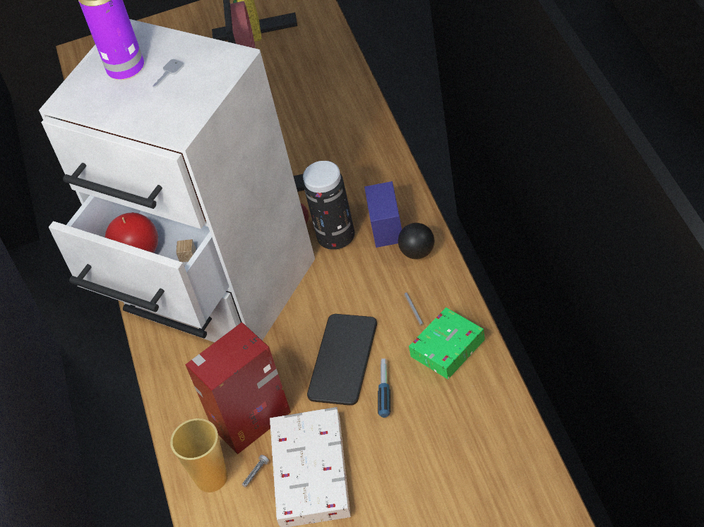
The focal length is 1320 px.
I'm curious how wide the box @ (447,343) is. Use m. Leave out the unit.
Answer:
0.09
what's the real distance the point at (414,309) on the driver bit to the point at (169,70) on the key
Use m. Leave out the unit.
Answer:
0.52
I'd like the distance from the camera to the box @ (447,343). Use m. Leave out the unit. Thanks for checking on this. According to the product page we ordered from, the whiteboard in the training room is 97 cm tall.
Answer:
1.91
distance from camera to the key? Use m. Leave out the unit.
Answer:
1.76
